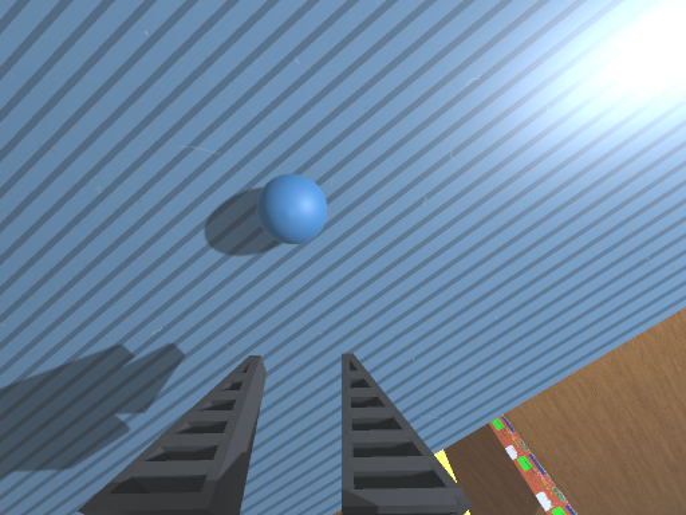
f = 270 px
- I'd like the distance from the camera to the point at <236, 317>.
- roughly 20.9 centimeters
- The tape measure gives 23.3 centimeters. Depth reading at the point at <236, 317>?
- 23.3 centimeters
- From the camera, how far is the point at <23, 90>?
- roughly 17.9 centimeters
